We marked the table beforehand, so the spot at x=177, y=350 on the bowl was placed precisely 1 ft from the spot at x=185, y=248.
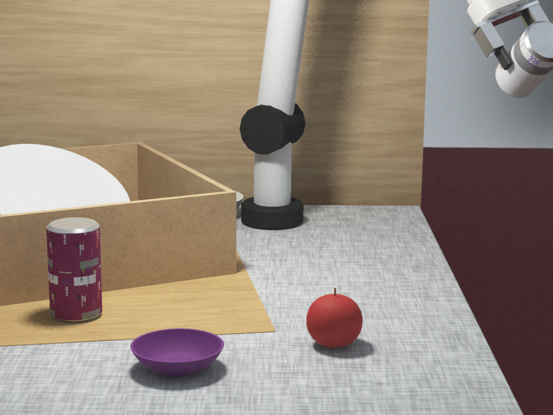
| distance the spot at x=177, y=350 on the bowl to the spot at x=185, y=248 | 1 ft |
